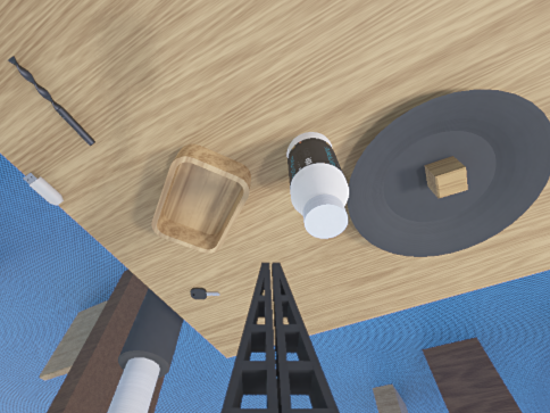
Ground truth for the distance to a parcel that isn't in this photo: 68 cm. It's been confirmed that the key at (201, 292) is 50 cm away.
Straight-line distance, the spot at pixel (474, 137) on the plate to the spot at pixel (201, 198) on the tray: 33 cm.
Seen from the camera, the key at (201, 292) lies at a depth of 50 cm.
